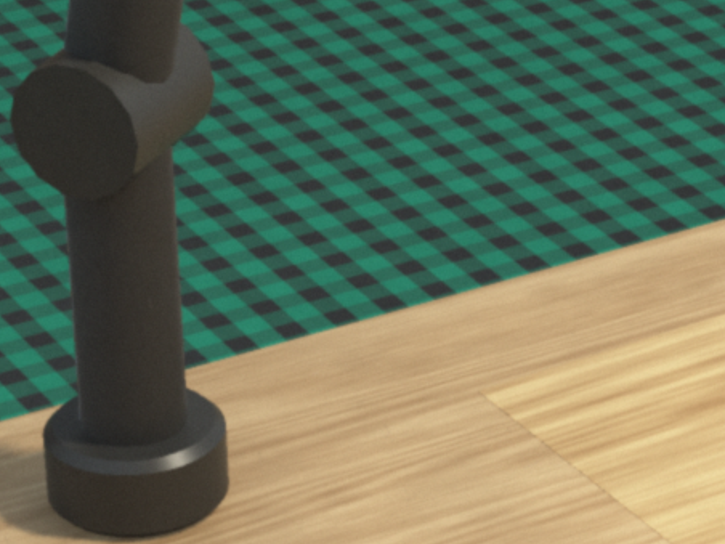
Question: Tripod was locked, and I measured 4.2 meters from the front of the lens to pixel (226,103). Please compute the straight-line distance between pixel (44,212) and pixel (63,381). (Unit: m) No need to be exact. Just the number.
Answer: 0.3

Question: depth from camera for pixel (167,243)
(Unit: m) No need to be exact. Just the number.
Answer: 1.9

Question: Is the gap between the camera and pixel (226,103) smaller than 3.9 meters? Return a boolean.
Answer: false

